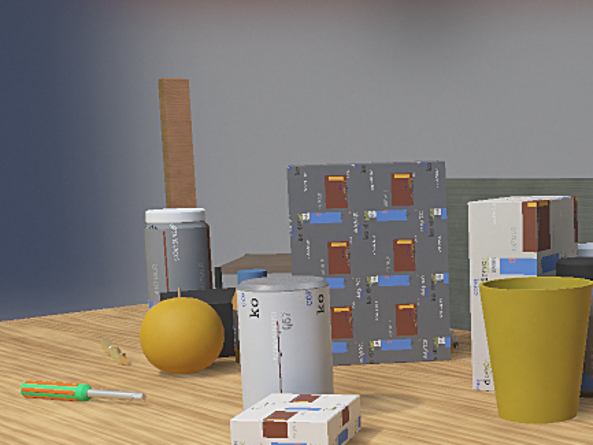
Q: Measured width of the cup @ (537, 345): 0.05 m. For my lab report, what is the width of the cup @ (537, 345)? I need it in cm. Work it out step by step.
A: True size ≈ 5.0 cm (from the question)
No estimate is needed, so the answer is 5.0 cm.
